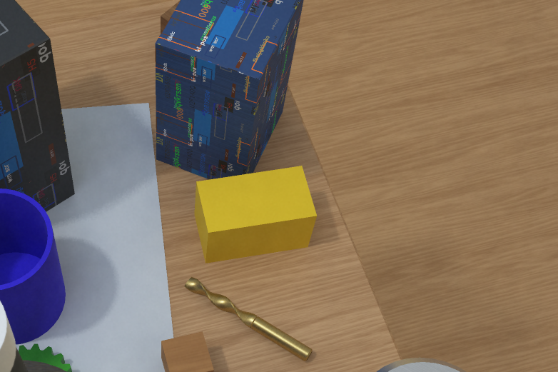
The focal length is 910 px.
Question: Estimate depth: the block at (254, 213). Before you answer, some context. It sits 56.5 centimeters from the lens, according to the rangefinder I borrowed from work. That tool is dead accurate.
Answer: According to the information above, 56.5 centimeters.

